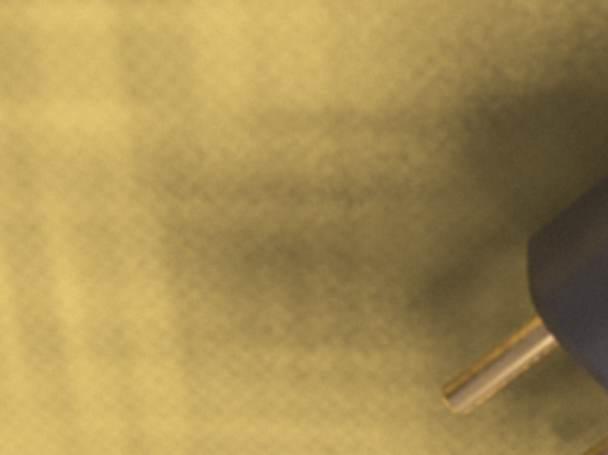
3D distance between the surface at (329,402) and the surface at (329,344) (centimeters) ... 0.9
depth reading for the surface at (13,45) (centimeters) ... 12.7
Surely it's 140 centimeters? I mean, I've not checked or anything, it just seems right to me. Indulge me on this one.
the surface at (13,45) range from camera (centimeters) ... 12.7
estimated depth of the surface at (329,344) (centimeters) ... 13.9
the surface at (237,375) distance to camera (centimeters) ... 14.3
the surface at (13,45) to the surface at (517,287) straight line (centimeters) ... 6.6
